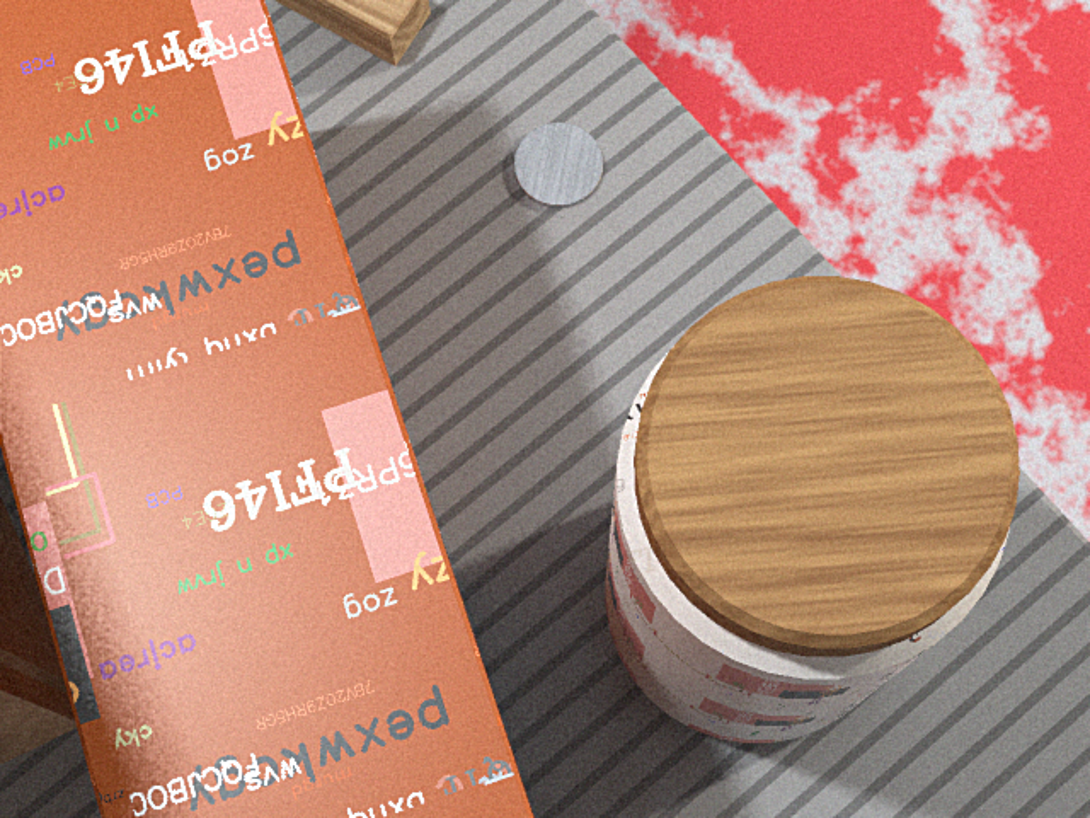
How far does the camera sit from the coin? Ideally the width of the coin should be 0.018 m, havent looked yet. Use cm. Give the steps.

True span ≈ 2.2 cm
Opposite edges: (515, 165), (602, 165)
Span in the image = 602 - 515 = 87 px
Focal length ≈ 1930 px
Depth = focal length * true span / span in the image = 1930 * 2.2 / 87 = 48.8 cm
